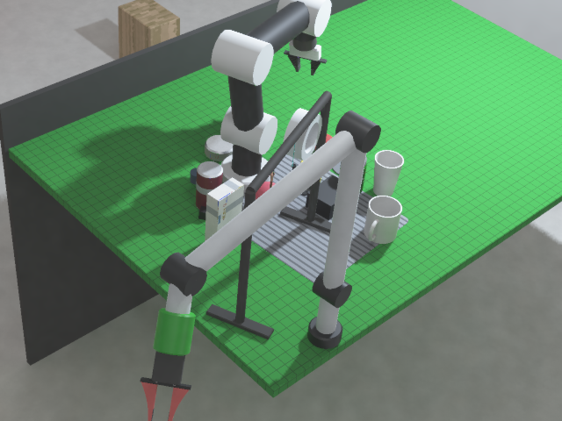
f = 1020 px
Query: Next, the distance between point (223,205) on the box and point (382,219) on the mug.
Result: 0.41 metres.
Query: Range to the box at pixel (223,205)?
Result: 2.43 metres.
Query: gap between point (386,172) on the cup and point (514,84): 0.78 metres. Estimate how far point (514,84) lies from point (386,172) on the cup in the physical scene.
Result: 0.78 metres.
